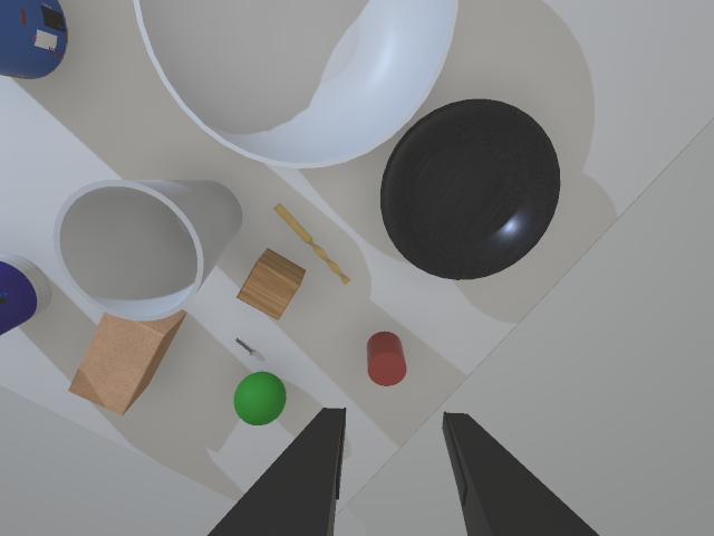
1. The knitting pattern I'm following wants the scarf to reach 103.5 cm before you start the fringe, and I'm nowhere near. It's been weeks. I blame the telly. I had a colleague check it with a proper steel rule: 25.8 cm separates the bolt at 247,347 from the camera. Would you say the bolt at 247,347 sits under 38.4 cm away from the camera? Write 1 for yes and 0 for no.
1
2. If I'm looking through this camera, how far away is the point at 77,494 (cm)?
128.8 cm
